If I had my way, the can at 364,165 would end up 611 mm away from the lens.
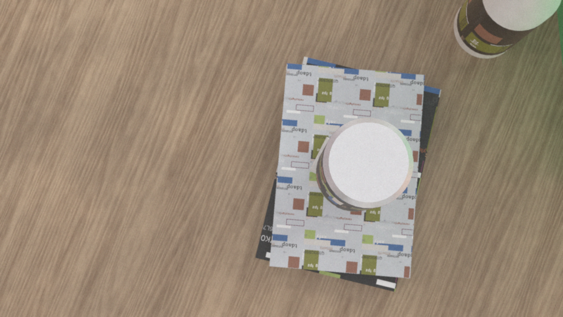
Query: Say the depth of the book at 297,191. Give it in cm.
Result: Somewhere near 76.7 cm.
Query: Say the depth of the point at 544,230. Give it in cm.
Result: Its depth is about 79.8 cm.
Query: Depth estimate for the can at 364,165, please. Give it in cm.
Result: The camera is 61.6 cm from the can at 364,165.
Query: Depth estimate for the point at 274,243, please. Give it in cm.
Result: About 76.3 cm from the camera.
